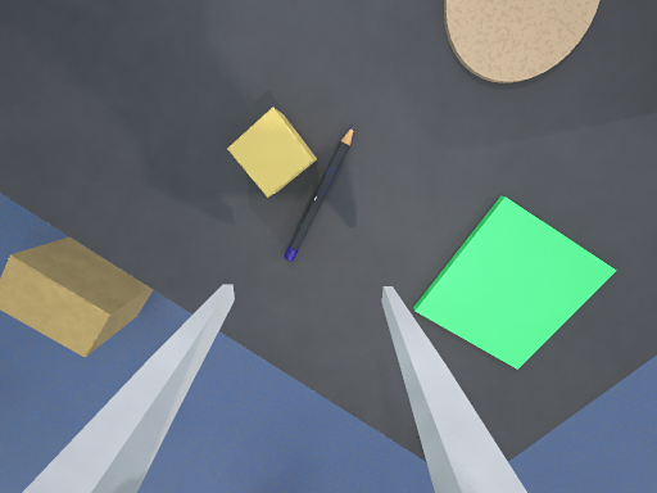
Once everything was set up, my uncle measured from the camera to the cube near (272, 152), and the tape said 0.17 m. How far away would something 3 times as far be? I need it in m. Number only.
0.51

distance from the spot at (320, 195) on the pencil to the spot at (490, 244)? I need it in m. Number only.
0.133

